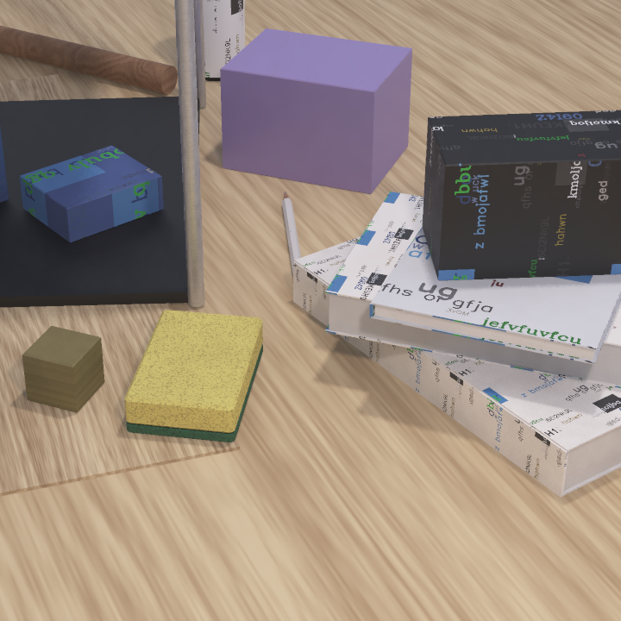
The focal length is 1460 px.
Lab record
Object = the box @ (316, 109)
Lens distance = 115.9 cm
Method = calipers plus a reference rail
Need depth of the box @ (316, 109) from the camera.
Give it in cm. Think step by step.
Distance = 115.9 cm (given)
So the depth is 115.9 cm.
